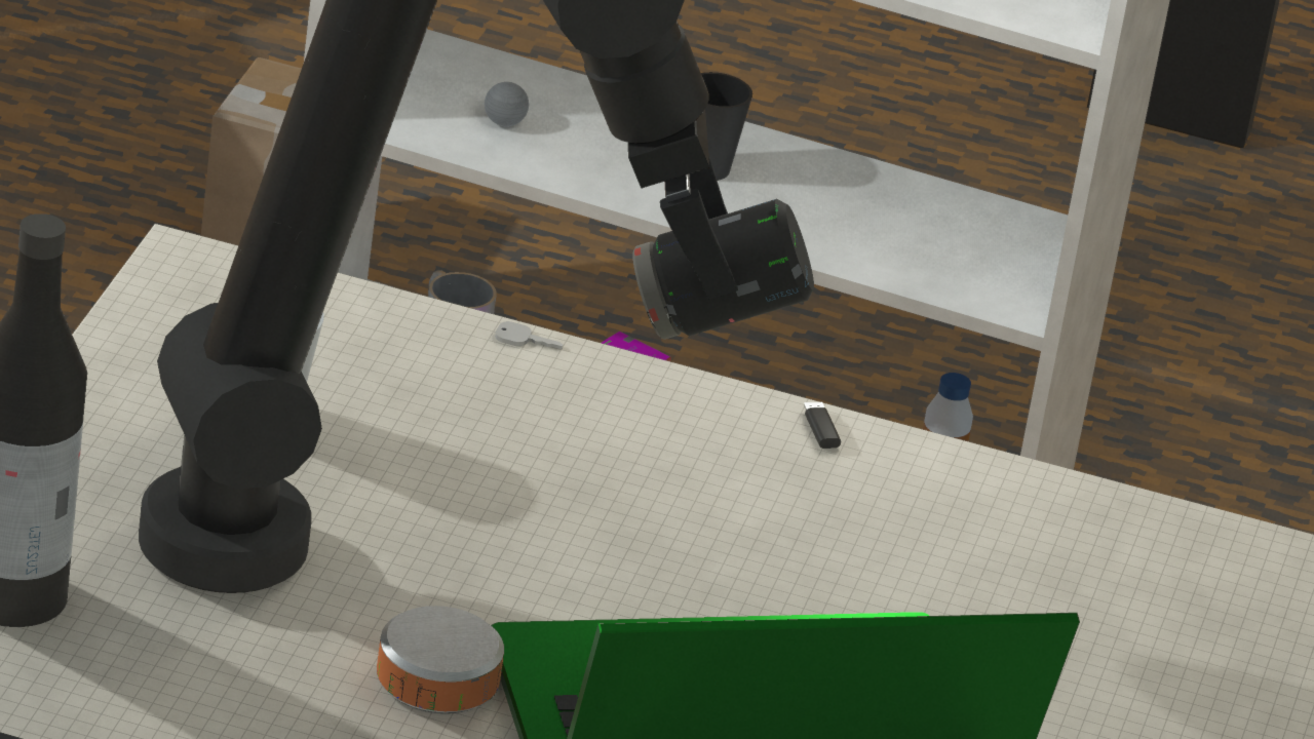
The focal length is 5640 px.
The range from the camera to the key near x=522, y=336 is 14ft.
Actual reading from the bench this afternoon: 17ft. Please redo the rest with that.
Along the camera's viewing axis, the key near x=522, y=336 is 17ft out.
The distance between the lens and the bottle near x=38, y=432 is 15ft.
